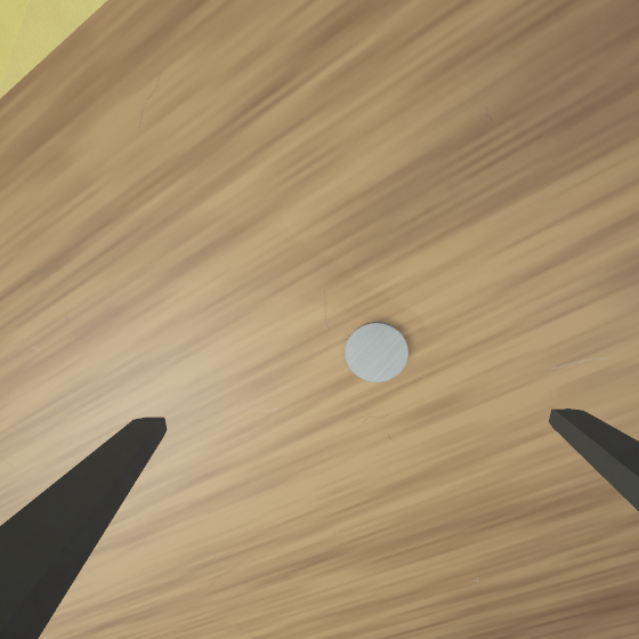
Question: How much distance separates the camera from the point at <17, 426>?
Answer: 154mm

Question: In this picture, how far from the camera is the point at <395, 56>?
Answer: 102mm

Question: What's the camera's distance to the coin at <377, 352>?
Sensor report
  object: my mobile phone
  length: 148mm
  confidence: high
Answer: 123mm

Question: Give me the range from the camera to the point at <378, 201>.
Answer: 113mm

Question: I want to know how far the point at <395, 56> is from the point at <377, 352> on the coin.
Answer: 93mm

